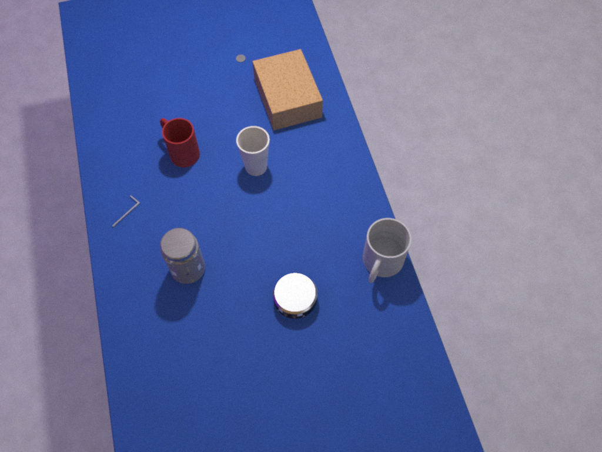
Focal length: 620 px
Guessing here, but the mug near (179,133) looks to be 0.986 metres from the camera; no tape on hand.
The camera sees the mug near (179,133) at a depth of 1.345 metres.
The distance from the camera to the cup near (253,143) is 1.318 metres.
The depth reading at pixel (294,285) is 1.188 metres.
